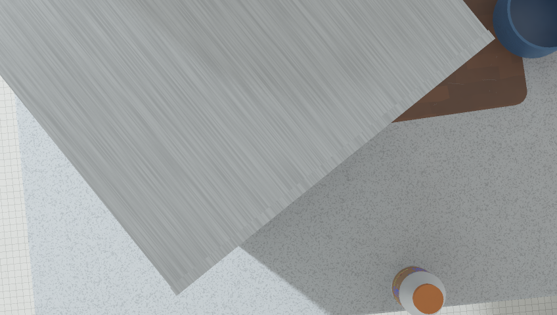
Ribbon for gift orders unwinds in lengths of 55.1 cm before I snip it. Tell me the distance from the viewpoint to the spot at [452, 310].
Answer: 216.7 cm.
